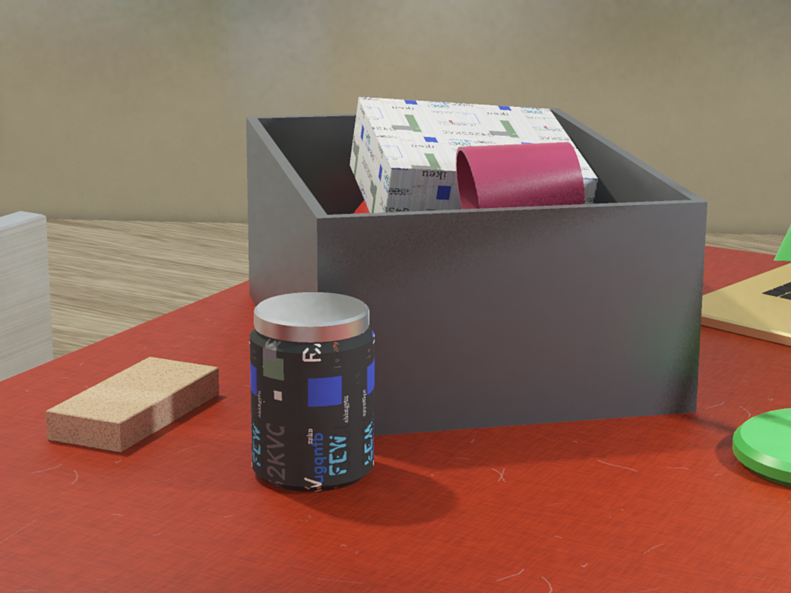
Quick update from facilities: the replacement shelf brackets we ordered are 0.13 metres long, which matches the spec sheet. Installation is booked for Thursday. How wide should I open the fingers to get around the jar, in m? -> 0.08 metres
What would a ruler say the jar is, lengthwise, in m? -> 0.14 metres
